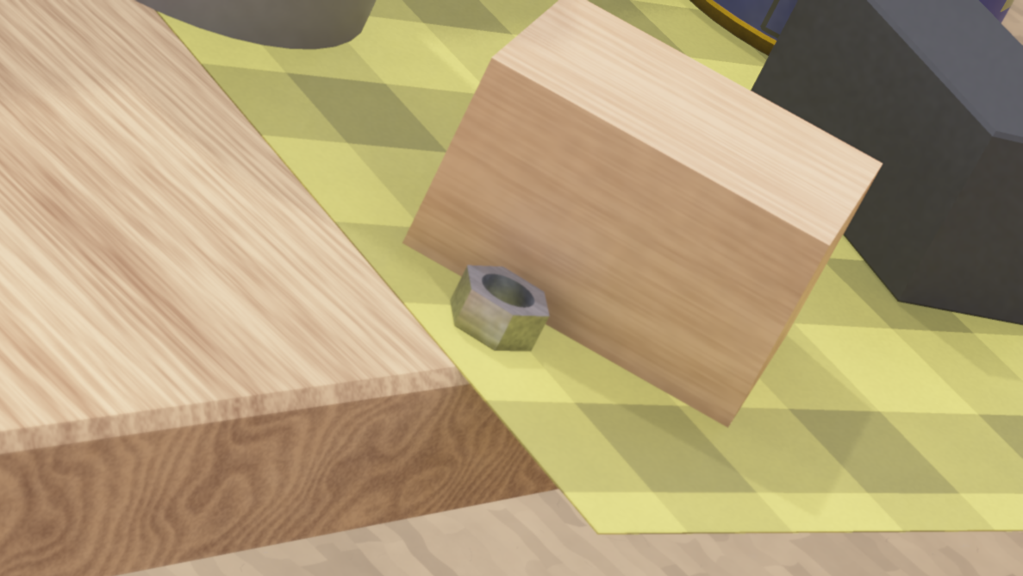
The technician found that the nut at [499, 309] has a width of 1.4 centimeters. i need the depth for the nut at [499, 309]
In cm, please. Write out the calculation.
True size ~ 1.4 cm (your figure)
Edges: (457, 287), (541, 330)
Apparent size = sqrt((541 - 457)**2 + (330 - 287)**2) = 94 px
Focal length ~ 3110 px
Distance = focal length * true size / apparent size = 3110 * 1.4 / 94 = 46.3 cm
